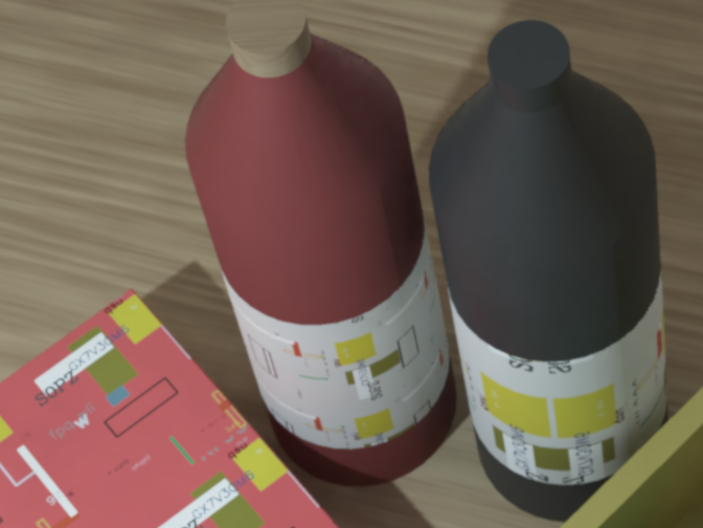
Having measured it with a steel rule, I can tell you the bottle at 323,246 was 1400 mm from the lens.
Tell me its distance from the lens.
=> 1400 mm
